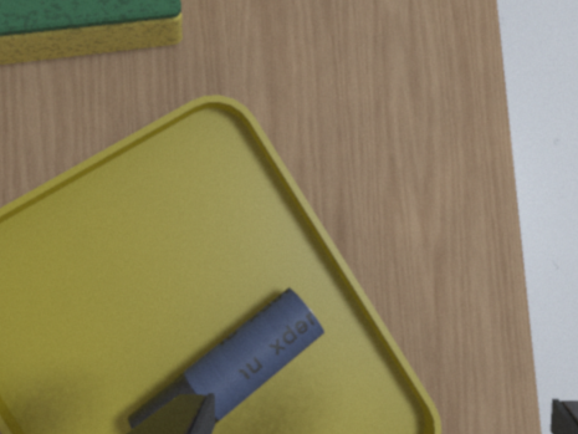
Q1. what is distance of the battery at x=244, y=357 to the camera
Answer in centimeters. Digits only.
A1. 23

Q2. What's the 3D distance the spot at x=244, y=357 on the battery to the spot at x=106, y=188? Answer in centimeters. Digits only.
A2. 7.9

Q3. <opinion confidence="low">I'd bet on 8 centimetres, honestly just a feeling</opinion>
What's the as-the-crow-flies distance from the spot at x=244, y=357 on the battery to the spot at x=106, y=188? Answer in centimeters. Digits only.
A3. 7.9

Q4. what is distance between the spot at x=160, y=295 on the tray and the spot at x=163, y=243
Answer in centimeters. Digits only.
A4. 1.9

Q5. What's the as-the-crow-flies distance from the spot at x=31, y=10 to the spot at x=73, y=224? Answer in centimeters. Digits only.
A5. 7.4

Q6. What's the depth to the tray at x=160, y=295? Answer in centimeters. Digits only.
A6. 24.8

